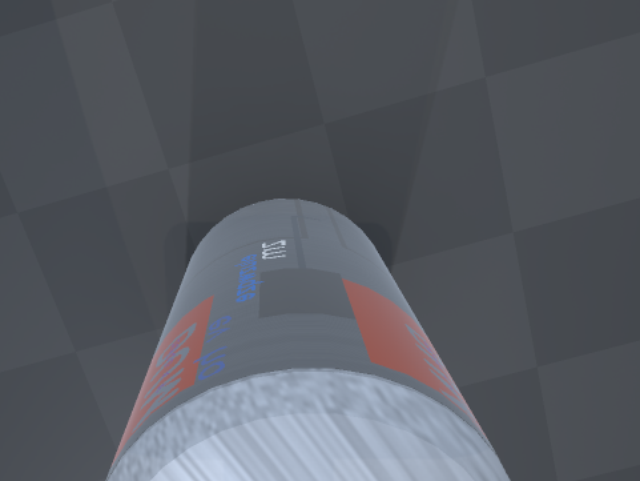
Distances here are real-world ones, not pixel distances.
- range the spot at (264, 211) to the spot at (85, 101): 6.4 centimeters
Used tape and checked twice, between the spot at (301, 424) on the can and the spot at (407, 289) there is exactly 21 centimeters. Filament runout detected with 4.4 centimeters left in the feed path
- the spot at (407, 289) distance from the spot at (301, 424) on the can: 21 centimeters
